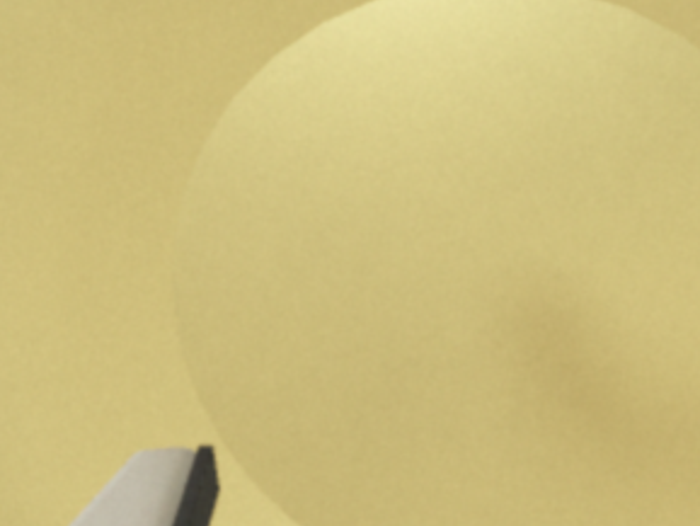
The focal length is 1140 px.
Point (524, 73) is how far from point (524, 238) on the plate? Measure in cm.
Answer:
3.7
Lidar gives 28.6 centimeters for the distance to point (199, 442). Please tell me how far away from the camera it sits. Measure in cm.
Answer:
28.6
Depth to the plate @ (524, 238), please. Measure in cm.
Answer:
24.8
